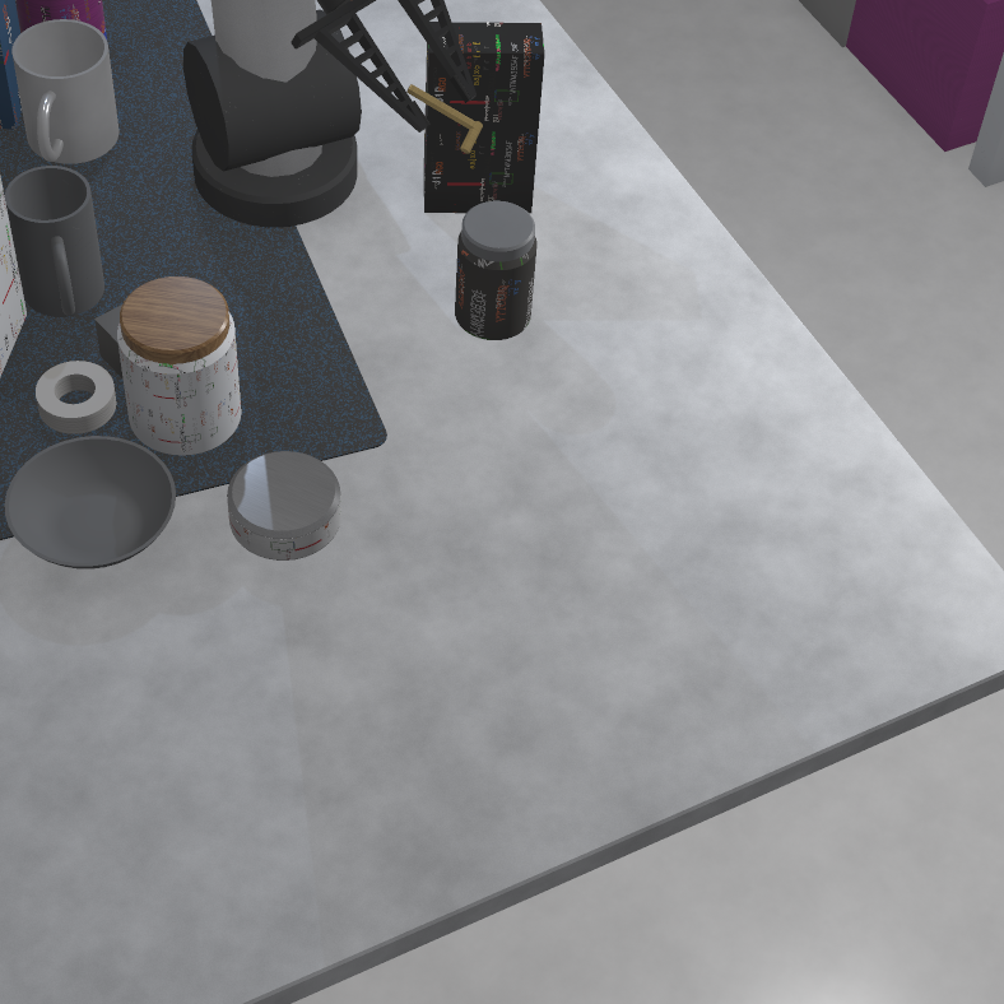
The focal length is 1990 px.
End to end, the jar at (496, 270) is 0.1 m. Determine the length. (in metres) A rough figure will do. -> 0.1 m
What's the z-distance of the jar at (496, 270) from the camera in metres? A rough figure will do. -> 1.4 m
